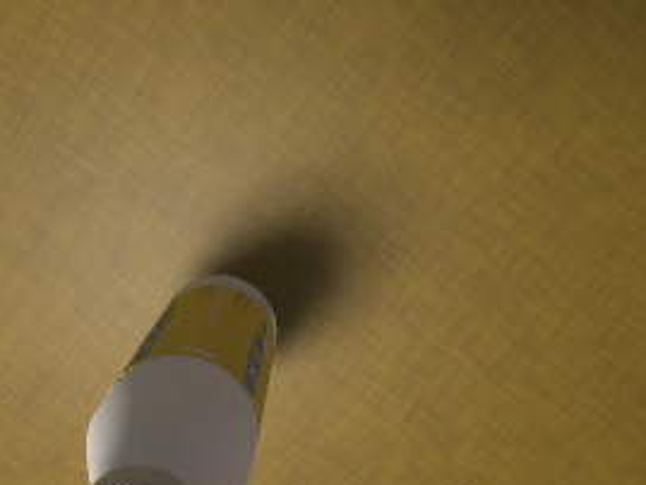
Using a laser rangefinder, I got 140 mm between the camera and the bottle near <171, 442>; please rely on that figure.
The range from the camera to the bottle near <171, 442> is 140 mm.
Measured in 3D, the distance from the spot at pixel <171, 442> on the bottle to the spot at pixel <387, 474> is 128 mm.
